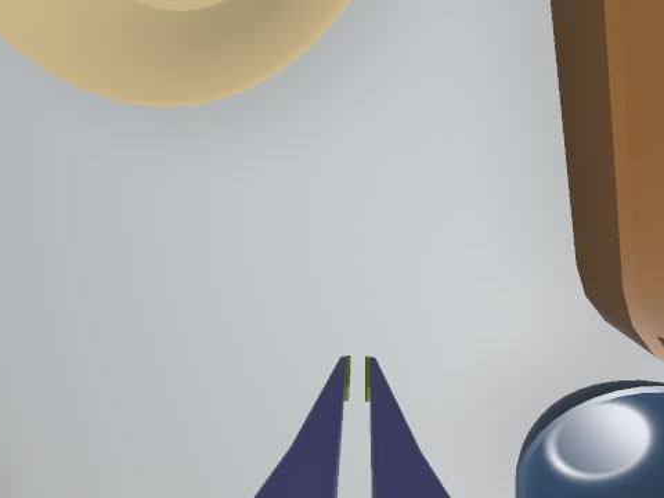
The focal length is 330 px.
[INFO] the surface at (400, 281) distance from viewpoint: 155 millimetres
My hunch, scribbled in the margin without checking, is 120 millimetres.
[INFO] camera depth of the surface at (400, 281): 155 millimetres
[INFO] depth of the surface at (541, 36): 121 millimetres
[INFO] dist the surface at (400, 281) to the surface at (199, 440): 154 millimetres
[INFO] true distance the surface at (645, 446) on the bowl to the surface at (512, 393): 70 millimetres
